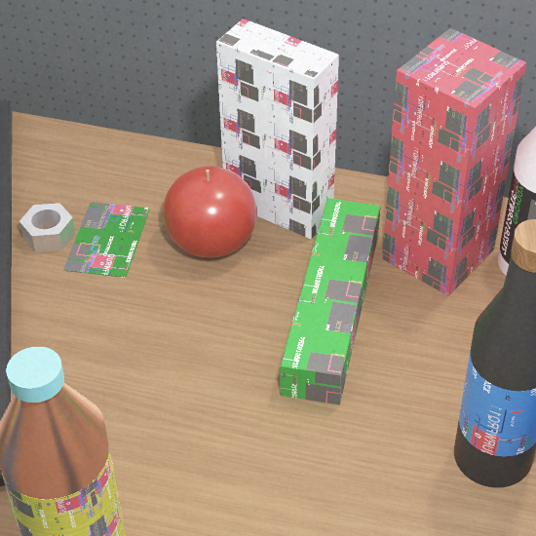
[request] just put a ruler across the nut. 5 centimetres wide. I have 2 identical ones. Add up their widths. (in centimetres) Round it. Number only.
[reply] 10
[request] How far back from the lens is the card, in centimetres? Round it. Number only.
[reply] 119
